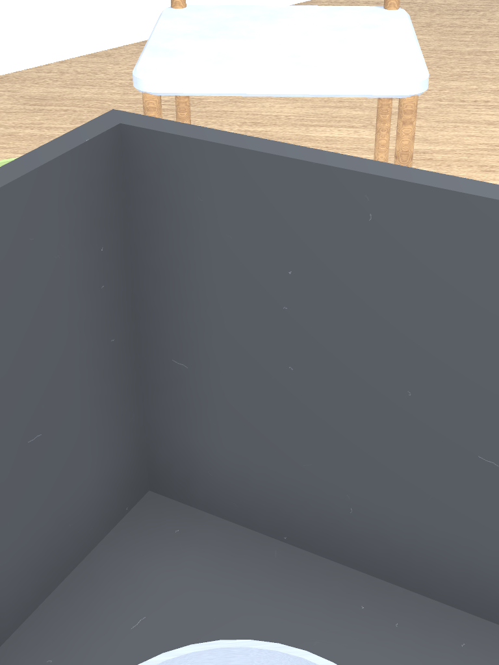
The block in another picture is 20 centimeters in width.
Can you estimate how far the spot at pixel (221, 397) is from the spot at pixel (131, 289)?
5.4 centimeters
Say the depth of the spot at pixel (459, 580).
36.4 centimeters
